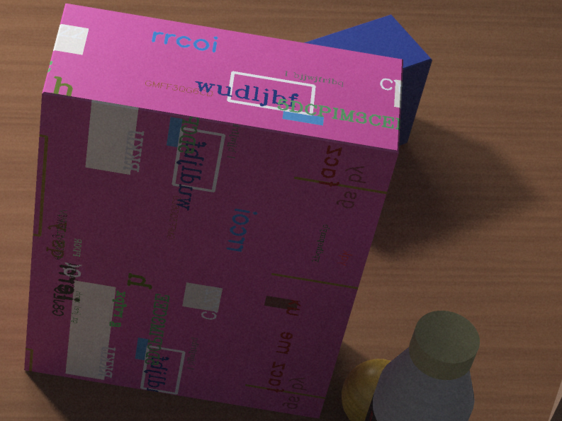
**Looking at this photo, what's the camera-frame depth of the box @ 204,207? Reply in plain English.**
I'd say 30.7 in.

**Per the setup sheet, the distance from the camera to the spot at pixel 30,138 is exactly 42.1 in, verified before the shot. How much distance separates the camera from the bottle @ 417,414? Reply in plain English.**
32.6 in.

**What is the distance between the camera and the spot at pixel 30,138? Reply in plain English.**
42.1 in.

